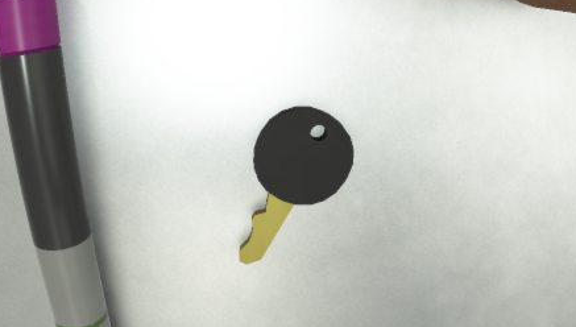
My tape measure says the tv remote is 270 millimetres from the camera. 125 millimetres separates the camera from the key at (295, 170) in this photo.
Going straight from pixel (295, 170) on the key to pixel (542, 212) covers 78 millimetres.
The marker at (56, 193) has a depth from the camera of 110 millimetres.
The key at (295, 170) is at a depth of 125 millimetres.
